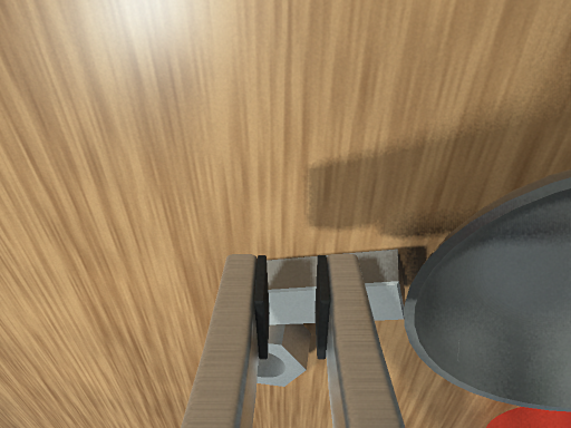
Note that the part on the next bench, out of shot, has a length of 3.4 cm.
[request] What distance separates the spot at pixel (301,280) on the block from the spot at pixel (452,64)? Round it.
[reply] 8 cm.
